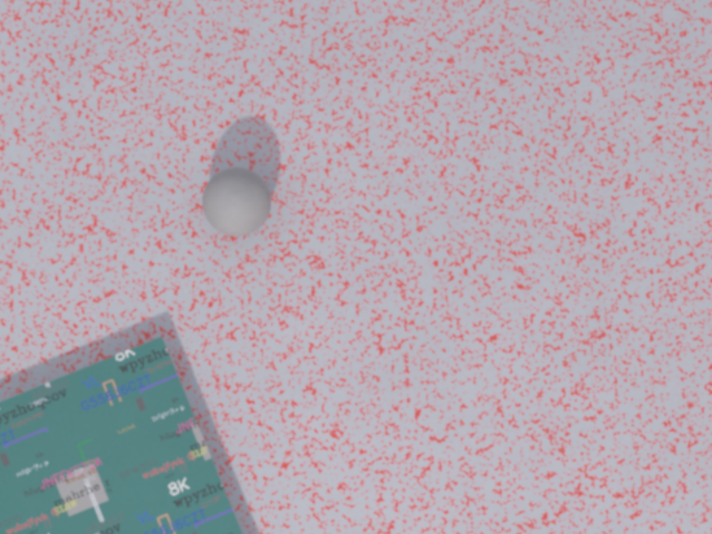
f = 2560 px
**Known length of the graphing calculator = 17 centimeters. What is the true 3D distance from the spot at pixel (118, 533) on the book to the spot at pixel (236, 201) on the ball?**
roughly 21 centimeters

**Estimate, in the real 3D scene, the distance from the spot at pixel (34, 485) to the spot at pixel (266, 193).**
roughly 23 centimeters

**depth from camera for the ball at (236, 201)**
roughly 156 centimeters

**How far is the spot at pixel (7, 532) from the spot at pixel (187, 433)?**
roughly 12 centimeters

